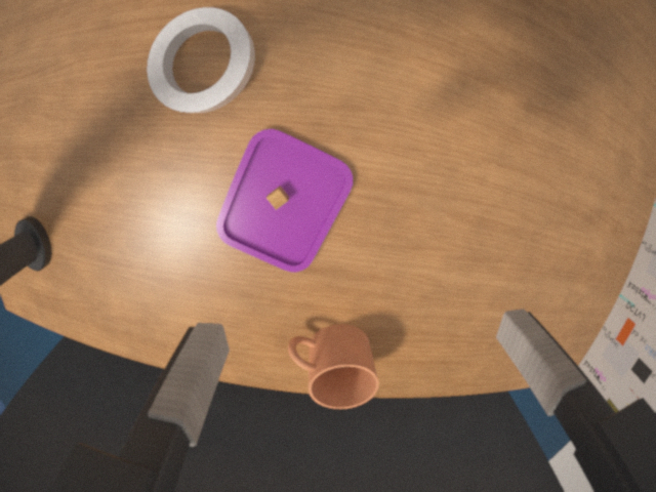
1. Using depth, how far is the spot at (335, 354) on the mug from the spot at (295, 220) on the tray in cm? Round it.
16
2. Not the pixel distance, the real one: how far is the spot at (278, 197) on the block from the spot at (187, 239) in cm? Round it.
13
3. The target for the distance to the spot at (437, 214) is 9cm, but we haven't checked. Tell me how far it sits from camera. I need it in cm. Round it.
34
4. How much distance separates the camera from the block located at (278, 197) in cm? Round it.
30
